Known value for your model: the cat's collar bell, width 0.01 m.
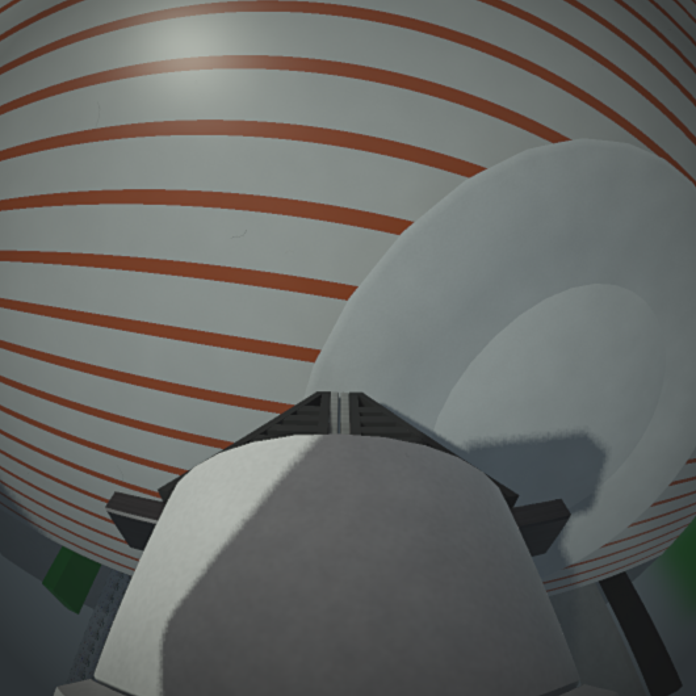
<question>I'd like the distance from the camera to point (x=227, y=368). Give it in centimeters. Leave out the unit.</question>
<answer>12.6</answer>
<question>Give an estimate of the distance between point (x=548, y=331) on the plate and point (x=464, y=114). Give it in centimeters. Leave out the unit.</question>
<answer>8.9</answer>
